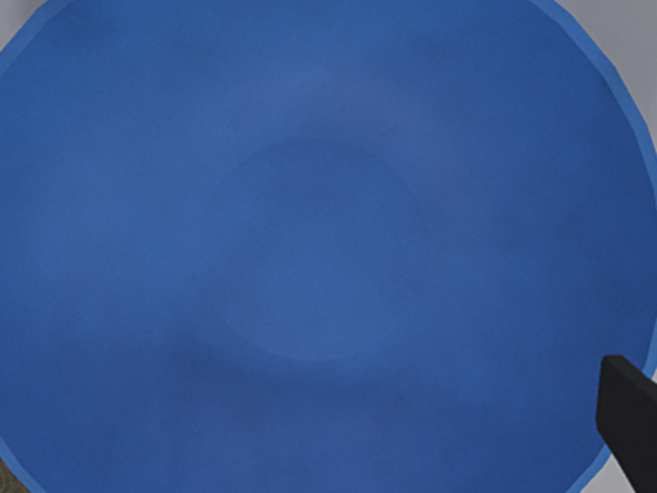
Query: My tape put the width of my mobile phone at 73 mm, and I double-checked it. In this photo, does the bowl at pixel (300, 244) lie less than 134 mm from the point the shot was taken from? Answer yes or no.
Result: no
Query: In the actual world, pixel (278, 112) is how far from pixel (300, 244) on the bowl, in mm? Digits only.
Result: 39
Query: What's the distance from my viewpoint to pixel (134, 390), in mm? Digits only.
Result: 192
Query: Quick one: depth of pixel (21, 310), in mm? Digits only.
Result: 171
